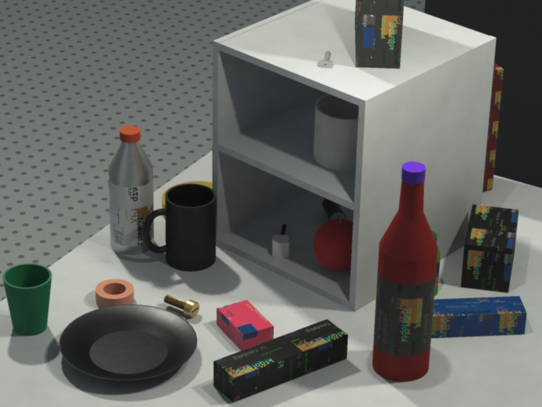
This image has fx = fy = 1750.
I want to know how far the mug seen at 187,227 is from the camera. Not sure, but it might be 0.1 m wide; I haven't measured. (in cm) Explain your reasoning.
Physical span ≈ 10.4 cm
Edges: (143, 227), (215, 227)
Apparent span = 215 - 143 = 72 px
Depth = focal length · physical span / apparent span = 1750 · 10.4 / 72 = 252.8 cm
